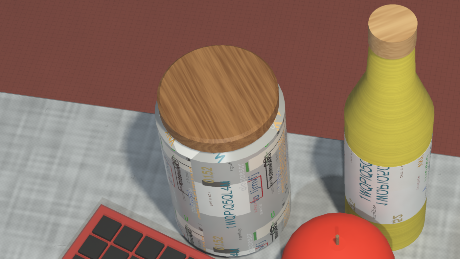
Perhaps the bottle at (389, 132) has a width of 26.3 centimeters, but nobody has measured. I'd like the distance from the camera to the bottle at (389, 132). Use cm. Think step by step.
Physical size: about 5.9 cm
Endpoints: (344, 127), (432, 127)
Apparent size = 432 - 344 = 88 px
Focal length: about 1360 px
Distance = focal length * physical size / apparent size = 1360 * 5.9 / 88 = 91.2 cm
